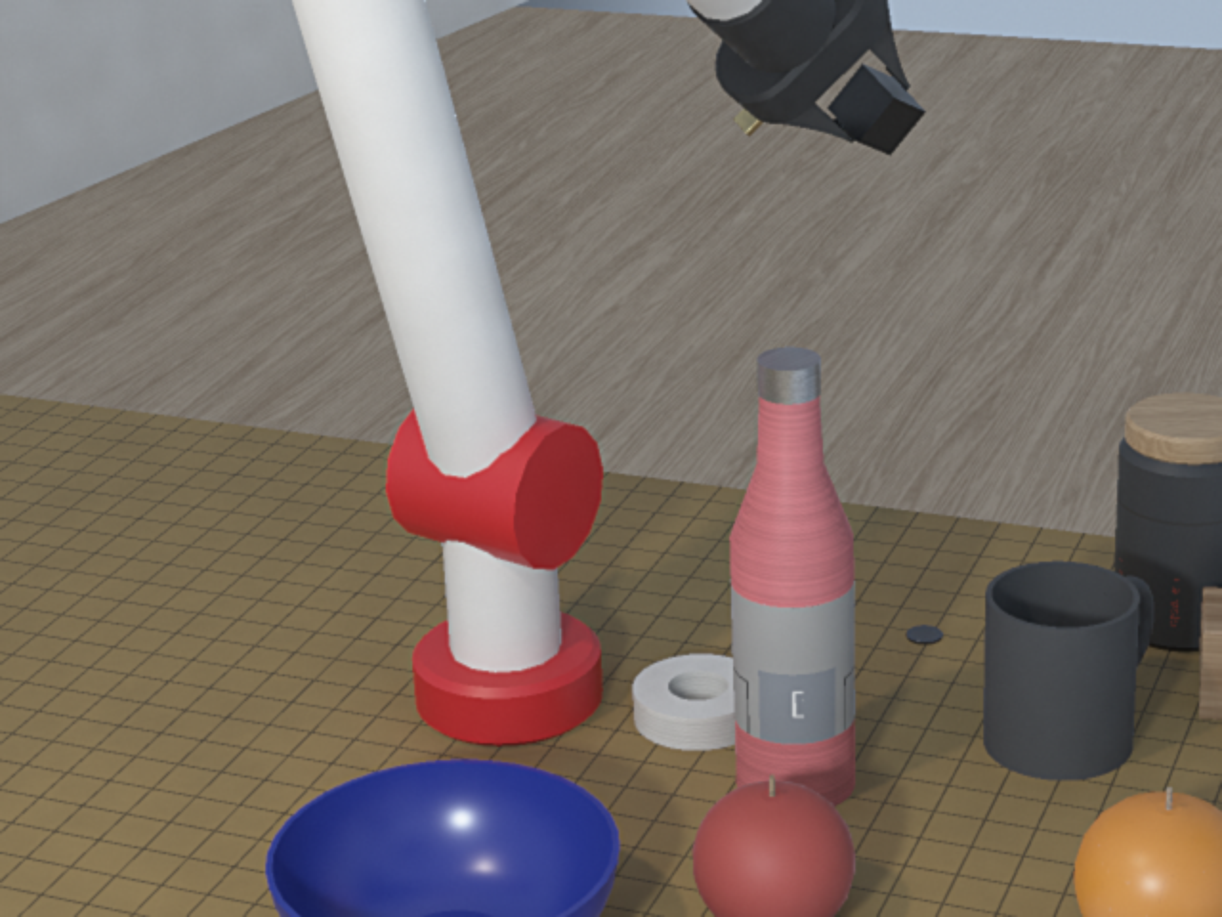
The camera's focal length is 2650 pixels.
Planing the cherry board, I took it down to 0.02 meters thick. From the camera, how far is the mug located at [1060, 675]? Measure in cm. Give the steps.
True size ≈ 7.5 cm
Edges: (984, 669), (1134, 673)
Size in pixels = sqrt((1134 - 984)^2 + (673 - 669)^2) = 150 px
Depth = focal length * true size / size in pixels = 2650 * 7.5 / 150 = 132.5 cm
